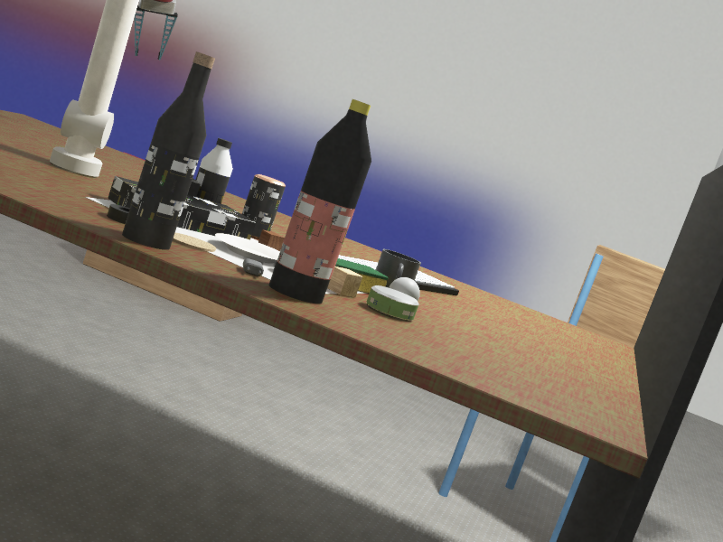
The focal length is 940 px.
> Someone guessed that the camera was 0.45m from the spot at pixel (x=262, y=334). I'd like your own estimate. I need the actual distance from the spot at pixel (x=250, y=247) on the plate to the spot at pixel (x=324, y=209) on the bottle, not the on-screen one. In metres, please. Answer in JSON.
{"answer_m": 0.35}
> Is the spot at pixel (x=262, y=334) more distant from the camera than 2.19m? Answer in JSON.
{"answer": true}
